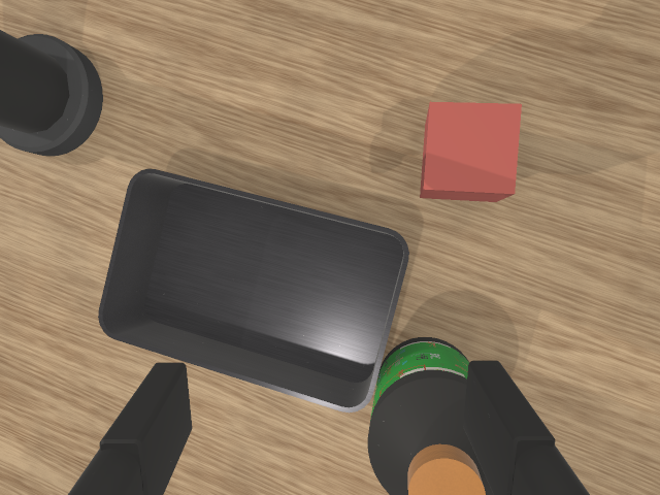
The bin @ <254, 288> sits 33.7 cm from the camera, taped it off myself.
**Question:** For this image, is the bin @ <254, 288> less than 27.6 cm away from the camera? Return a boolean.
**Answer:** false

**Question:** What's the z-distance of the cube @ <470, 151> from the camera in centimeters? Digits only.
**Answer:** 26.6

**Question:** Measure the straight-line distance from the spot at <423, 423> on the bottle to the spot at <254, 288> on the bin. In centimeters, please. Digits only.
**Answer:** 17.1

